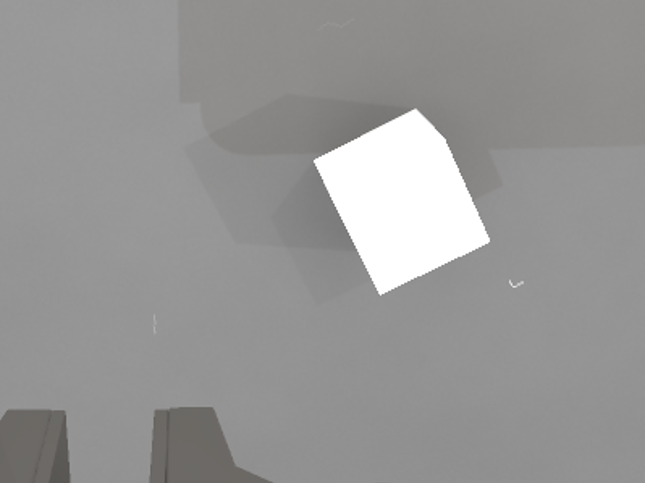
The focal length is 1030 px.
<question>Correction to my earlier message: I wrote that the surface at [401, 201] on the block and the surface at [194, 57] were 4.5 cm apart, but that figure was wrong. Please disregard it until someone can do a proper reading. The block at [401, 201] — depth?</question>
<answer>About 20.1 cm.</answer>
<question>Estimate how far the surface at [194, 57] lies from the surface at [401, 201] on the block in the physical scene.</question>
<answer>About 5.1 cm.</answer>
